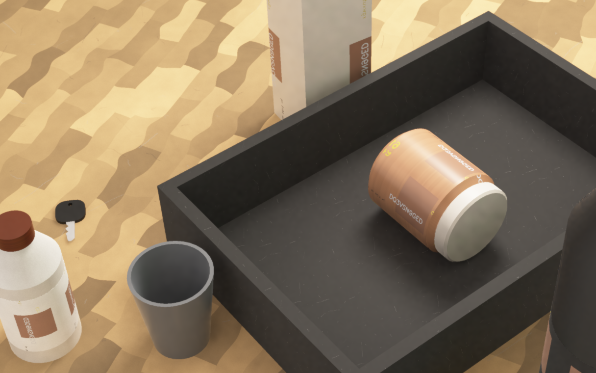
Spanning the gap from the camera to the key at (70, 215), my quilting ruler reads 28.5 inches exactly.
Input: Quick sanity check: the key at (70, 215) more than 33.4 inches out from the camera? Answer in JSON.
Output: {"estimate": false}
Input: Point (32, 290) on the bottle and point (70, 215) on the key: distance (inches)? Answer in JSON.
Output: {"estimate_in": 5.1}
